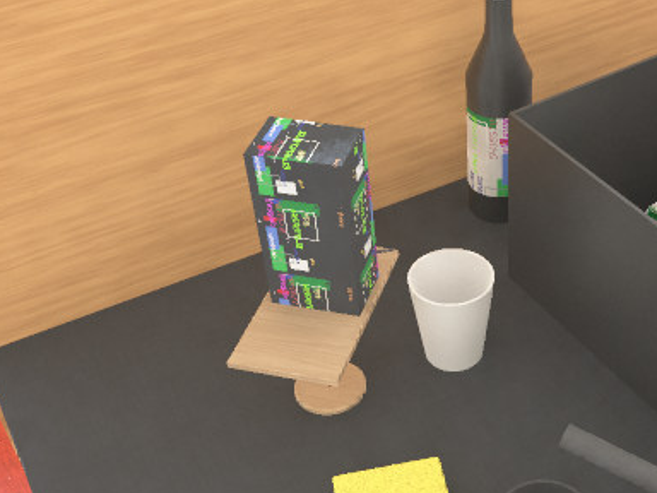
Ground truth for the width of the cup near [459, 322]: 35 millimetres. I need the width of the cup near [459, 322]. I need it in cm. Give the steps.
Actual span = 3.5 cm, as given
No estimate is needed, so the answer is 3.5 cm.
